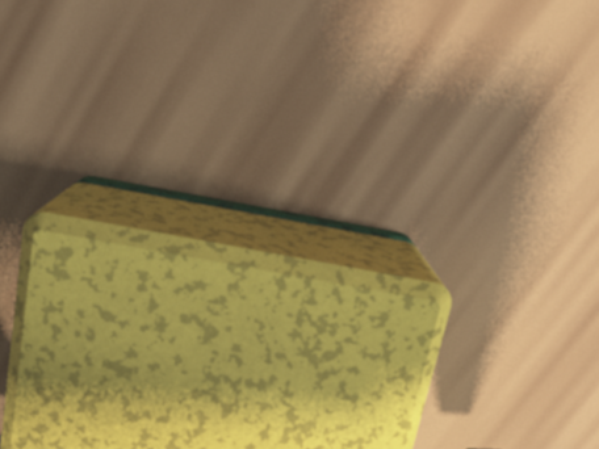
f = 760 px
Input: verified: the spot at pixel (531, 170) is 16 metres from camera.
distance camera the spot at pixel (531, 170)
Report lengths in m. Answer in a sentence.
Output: It looks closer to 0.132 metres, so I'd double-check that 16 metres.
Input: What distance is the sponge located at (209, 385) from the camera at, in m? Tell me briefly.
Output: Close to 0.104 metres.
